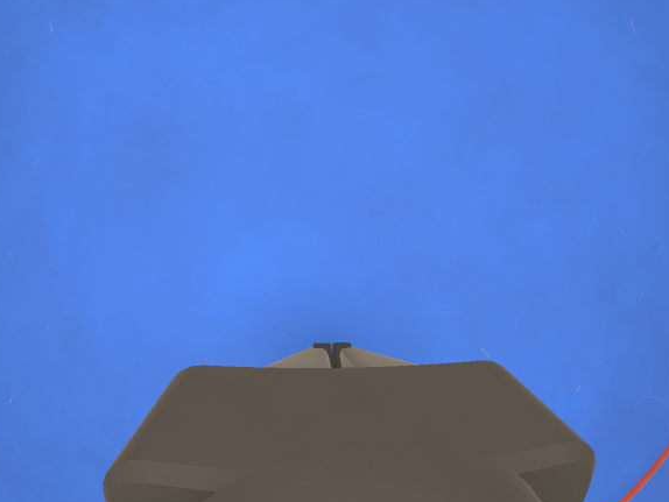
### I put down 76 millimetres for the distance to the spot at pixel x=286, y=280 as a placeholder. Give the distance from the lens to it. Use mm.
161 millimetres

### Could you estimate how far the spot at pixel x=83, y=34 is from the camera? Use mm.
142 millimetres

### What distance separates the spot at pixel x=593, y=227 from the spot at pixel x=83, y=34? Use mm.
250 millimetres

